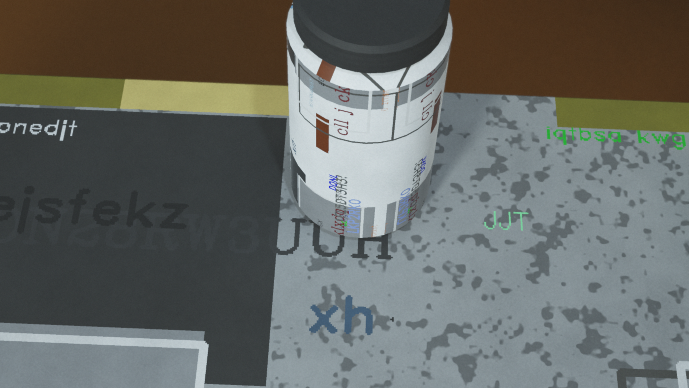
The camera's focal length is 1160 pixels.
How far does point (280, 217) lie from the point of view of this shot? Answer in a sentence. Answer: Its depth is about 531 mm.
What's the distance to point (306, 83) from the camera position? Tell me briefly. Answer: Around 445 mm.
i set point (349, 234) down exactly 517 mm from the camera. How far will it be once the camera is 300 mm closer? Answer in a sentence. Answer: That would be 217 mm.
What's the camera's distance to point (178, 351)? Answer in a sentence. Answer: The depth is 493 mm.
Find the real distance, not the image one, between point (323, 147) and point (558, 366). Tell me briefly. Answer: Straight line: 137 mm.
